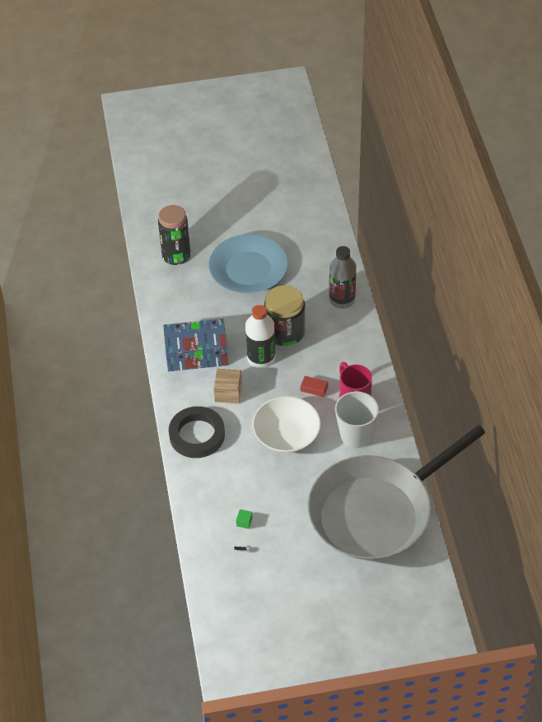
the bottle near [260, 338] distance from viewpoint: 3.21 m
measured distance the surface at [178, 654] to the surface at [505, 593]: 0.86 m
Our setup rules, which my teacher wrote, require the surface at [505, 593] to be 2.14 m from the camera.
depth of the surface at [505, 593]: 3.25 m
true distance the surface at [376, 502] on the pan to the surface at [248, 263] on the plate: 0.69 m
